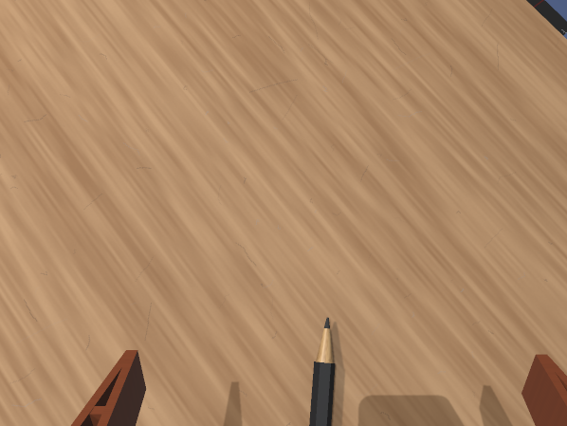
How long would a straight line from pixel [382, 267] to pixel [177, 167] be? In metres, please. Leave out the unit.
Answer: 0.109
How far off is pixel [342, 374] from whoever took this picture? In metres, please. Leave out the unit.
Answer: 0.216
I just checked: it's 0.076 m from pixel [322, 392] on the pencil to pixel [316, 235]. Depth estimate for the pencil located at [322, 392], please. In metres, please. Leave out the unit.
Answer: 0.224
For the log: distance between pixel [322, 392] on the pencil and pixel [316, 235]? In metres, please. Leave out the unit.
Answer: 0.076
